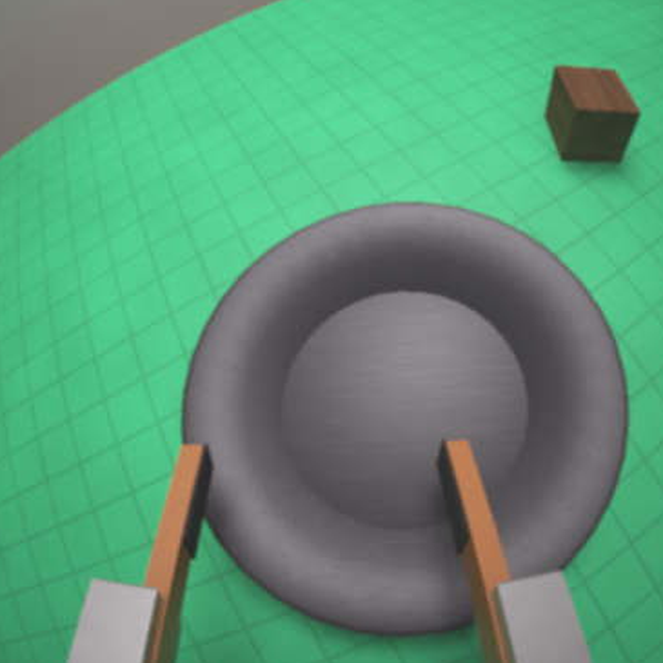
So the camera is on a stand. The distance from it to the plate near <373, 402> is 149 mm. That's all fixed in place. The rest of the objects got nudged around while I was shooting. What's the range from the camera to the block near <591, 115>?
around 151 mm
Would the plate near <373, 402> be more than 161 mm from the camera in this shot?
no
